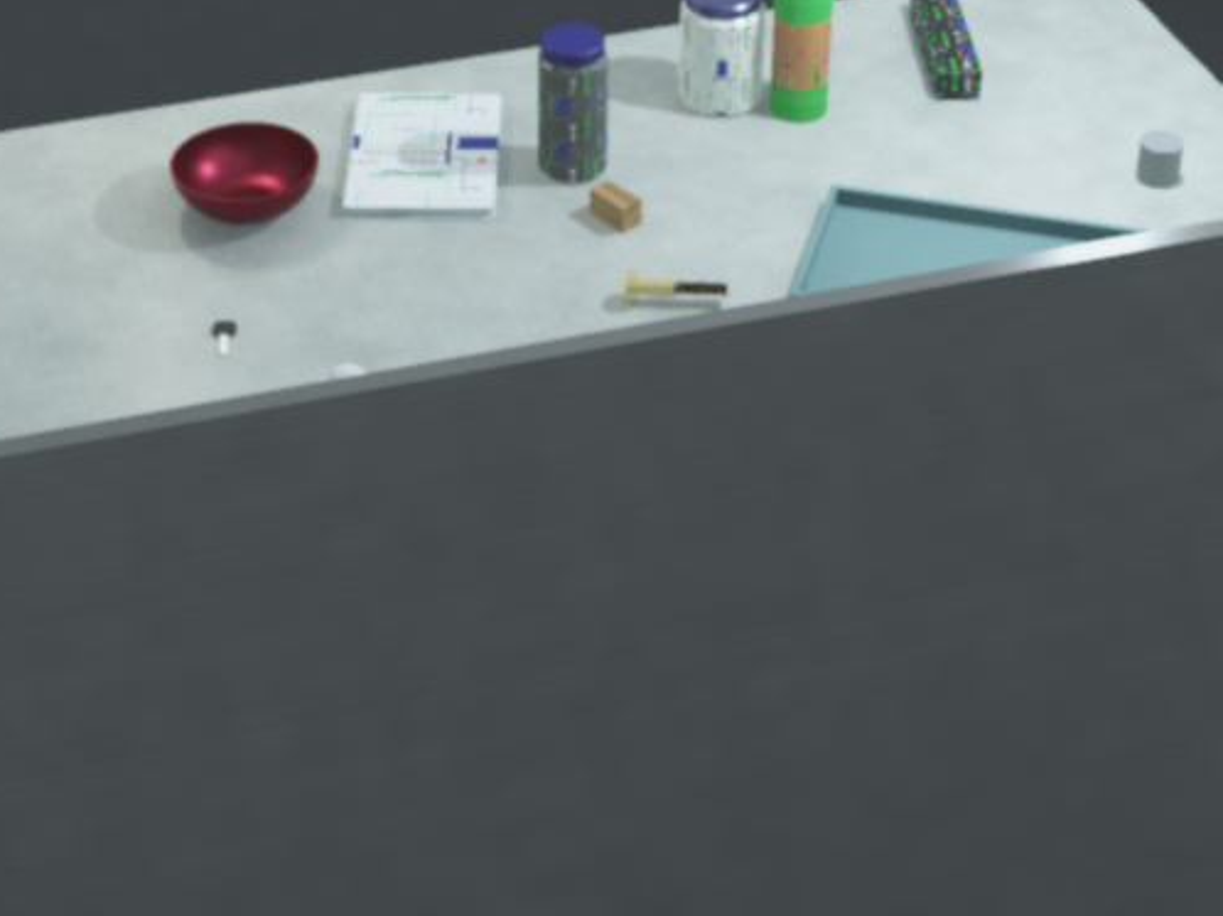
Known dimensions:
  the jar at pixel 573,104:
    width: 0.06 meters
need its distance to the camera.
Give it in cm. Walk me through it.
Actual size = 6.0 cm (given)
Endpoints: (539, 104), (607, 104)
Apparent size = 607 − 539 = 68 px
Focal length ≈ 2850 px
Distance = focal length × actual size / apparent size = 2850 × 6.0 / 68 = 251.5 cm
